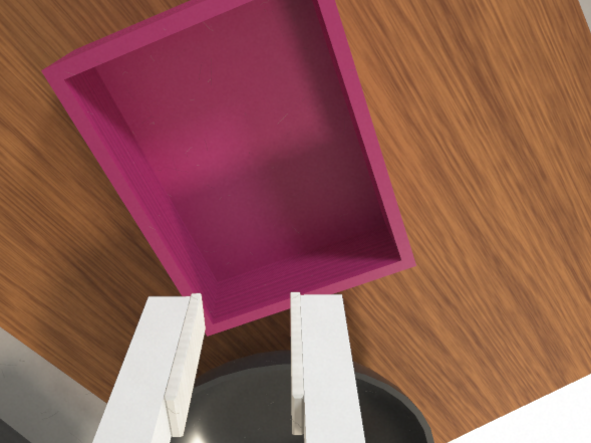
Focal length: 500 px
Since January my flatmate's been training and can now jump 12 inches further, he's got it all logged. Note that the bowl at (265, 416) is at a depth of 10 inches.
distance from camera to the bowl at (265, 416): 10 inches
